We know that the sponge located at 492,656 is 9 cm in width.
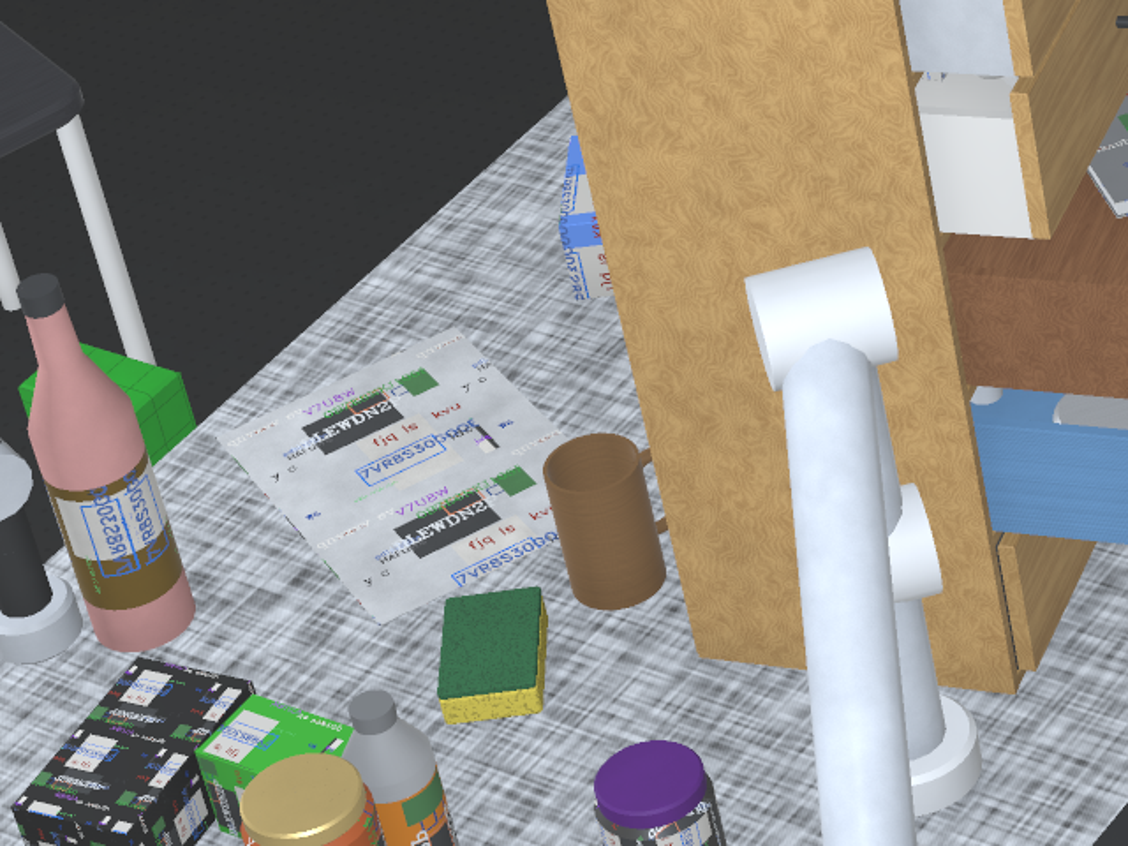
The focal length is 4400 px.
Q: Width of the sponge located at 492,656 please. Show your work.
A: Actual span ≈ 9.0 cm, as given
Answer: 9.0 cm
